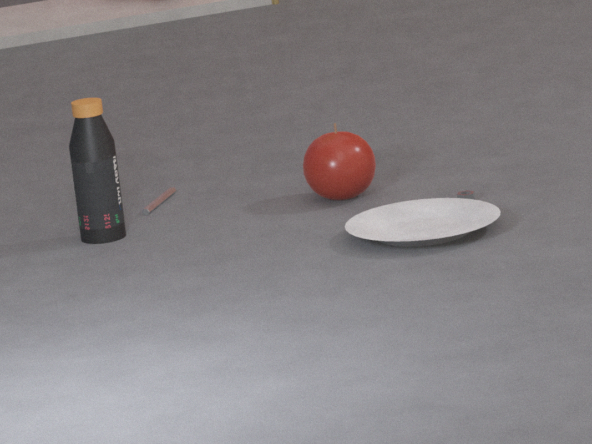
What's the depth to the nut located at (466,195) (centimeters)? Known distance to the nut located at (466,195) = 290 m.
About 286 cm, going by the photo. Is 290 m a typo?
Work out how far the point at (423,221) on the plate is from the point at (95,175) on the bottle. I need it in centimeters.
It comes to 33 cm.
